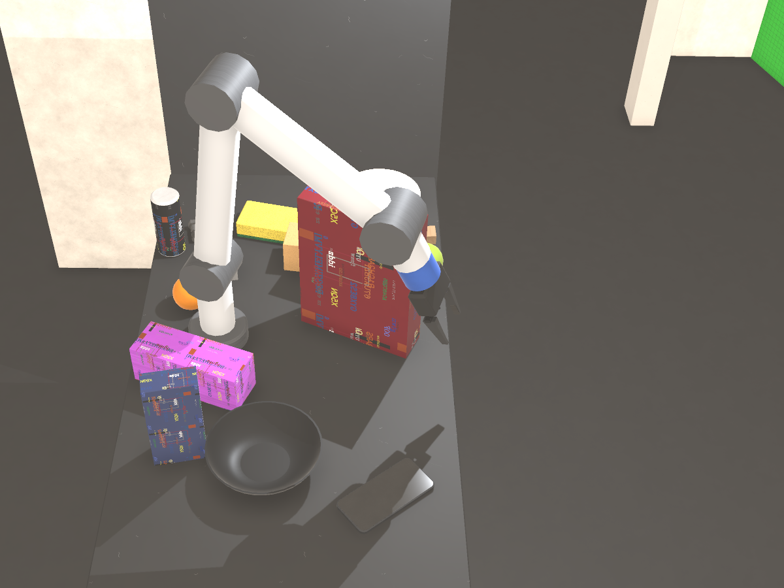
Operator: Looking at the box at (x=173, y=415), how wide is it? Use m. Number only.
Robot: 0.08
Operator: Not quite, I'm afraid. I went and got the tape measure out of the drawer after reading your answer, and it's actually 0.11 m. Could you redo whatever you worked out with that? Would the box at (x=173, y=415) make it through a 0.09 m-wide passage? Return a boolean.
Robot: False
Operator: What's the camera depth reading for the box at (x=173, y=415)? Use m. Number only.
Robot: 2.15
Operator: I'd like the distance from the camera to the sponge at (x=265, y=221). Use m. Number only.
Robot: 2.75
